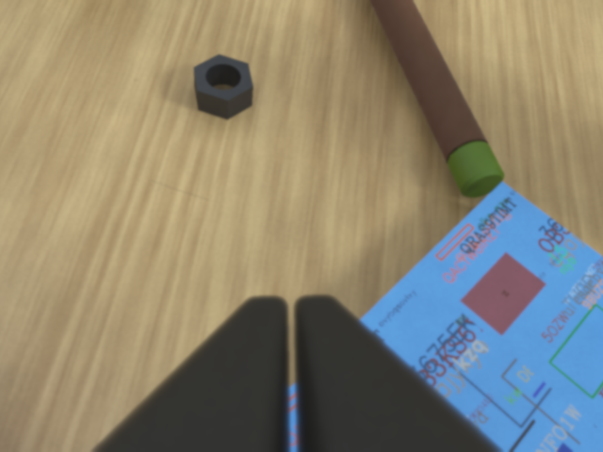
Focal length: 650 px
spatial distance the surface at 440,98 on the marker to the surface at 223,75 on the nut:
0.064 m.
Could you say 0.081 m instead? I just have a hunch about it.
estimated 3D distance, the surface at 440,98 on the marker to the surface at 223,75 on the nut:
0.064 m.
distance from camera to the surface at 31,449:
0.137 m.
